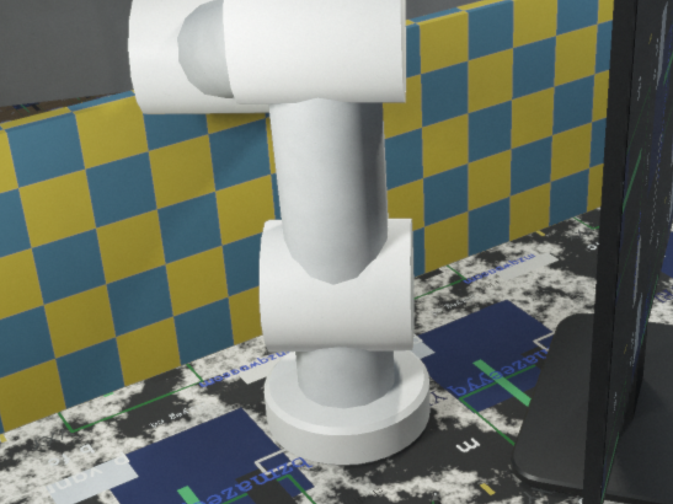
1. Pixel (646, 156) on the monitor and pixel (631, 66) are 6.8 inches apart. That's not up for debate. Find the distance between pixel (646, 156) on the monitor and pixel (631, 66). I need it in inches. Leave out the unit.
6.8
